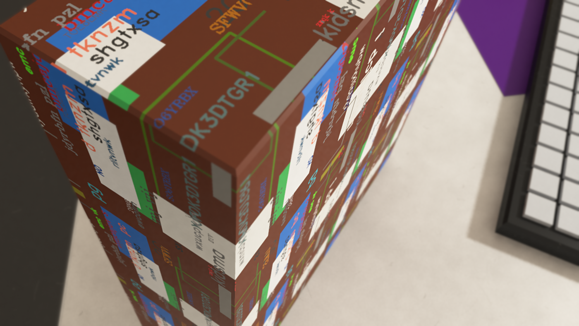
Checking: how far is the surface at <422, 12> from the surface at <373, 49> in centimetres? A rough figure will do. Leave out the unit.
4
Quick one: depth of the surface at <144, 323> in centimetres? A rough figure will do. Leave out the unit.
24
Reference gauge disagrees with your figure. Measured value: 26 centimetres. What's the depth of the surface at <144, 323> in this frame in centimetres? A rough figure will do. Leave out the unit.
26
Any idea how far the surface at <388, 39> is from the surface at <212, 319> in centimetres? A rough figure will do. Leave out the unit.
10
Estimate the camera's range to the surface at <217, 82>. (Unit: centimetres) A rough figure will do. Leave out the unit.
10
